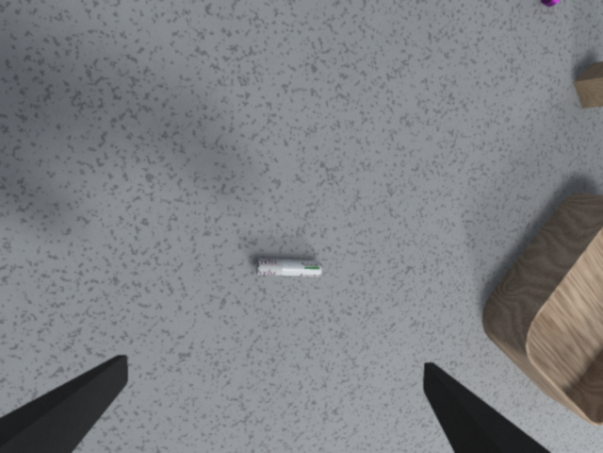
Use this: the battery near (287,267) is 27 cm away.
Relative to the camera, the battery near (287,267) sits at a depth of 27 cm.
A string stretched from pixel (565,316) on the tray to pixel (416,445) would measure 22 cm.
